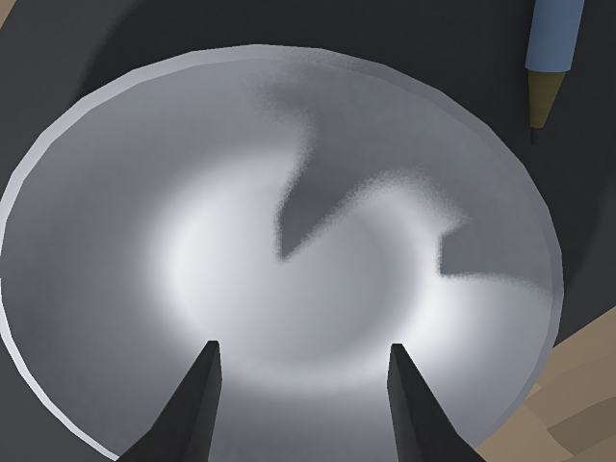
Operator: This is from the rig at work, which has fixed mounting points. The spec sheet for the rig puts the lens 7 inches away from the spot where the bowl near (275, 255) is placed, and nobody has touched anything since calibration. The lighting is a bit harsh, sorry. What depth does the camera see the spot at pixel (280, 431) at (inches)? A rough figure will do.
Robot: ~8 inches.
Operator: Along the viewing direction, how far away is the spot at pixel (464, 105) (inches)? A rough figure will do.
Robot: ~6 inches.
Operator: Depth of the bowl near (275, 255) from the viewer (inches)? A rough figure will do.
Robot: 7 inches.
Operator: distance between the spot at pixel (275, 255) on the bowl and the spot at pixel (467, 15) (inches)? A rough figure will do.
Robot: ~4 inches.
